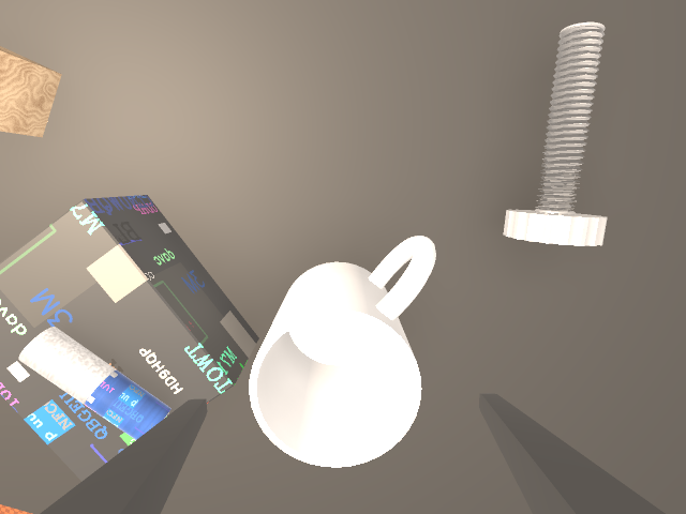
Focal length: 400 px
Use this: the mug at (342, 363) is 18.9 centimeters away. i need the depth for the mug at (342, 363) 18.9 centimeters from the camera.
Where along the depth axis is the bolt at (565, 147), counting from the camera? It's 15.2 centimeters away.
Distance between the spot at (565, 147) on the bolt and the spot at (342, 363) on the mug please I get 13.1 centimeters.
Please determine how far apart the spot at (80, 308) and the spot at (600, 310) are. Straight line: 21.8 centimeters.
